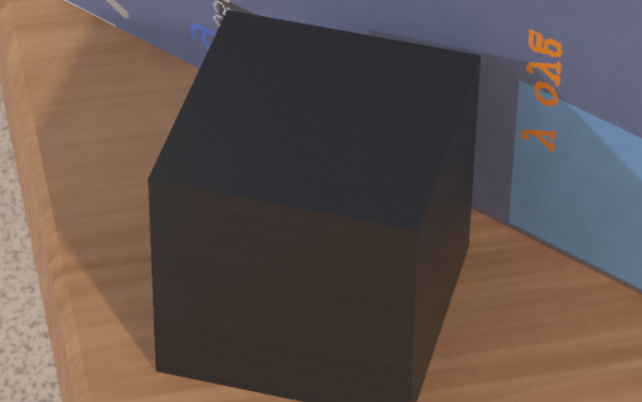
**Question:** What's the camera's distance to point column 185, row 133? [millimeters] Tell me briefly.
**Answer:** Estimated at 401 millimetres.

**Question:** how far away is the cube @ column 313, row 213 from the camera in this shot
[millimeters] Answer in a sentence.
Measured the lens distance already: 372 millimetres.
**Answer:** That's 372 millimetres.

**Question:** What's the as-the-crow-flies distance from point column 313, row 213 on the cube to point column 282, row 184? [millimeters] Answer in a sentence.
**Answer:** I get 7 millimetres.

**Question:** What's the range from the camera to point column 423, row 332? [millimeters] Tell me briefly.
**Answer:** 391 millimetres.

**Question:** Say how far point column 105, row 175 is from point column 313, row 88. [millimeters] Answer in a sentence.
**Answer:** It comes to 54 millimetres.

